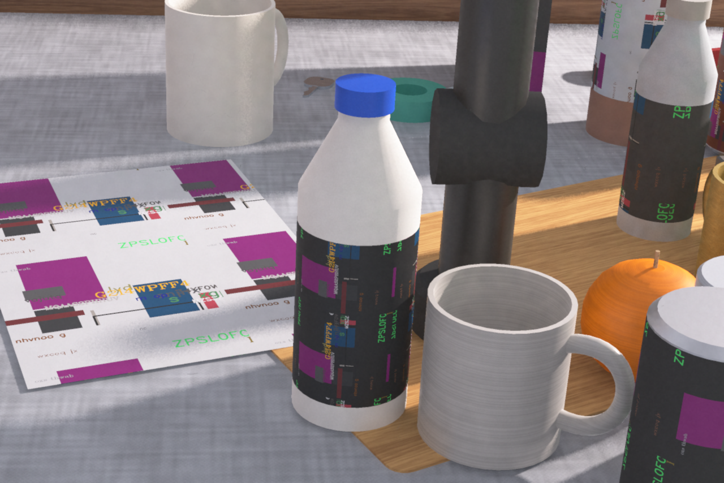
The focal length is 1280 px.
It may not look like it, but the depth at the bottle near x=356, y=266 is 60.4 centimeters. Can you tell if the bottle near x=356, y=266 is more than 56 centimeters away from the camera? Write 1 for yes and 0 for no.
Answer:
1
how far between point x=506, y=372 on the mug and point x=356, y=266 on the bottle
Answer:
8.6 centimeters
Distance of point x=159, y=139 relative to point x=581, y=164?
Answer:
32.9 centimeters
